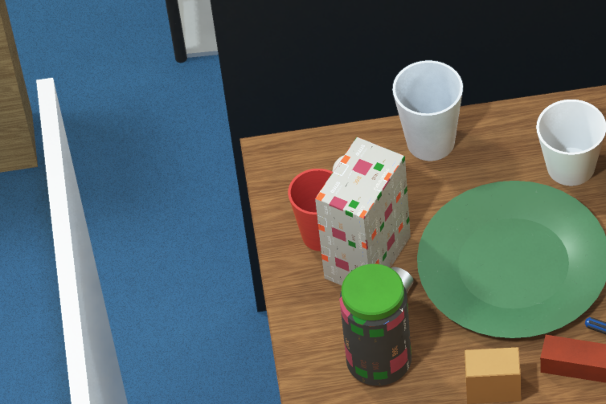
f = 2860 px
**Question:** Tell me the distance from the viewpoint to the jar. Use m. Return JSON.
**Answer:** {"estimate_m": 3.28}

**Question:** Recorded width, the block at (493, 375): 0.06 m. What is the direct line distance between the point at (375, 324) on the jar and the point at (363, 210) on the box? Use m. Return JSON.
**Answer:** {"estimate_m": 0.14}

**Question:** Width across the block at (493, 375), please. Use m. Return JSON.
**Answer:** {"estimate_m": 0.06}

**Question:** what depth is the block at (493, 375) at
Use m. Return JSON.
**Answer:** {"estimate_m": 3.15}

